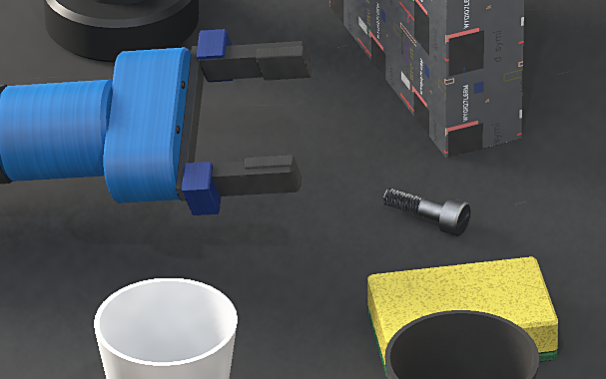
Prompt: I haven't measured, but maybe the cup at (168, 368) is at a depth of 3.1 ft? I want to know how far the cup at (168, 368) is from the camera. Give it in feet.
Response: It's 7.3 ft away.

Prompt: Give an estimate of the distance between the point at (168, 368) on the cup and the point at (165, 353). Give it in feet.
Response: They're about 0.3 ft apart.

